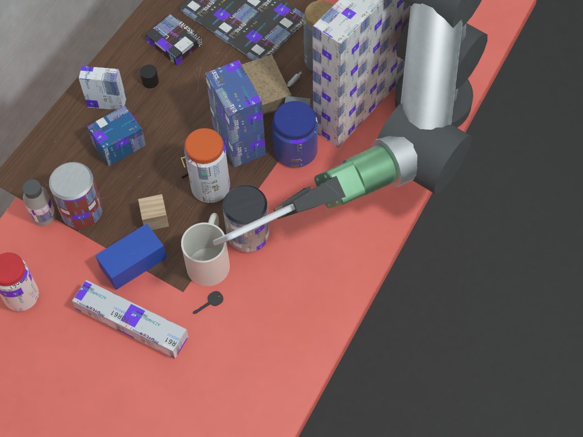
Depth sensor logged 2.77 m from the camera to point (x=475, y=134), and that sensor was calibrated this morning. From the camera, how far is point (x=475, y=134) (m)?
2.77 m
